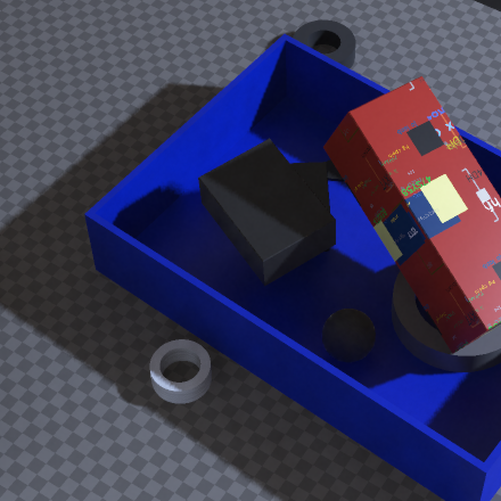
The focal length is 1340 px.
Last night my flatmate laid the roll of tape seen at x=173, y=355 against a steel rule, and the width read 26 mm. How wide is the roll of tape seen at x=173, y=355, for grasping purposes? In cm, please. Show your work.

Actual span ≈ 2.6 cm (as stated)
No estimate is needed, so the answer is 2.6 cm.
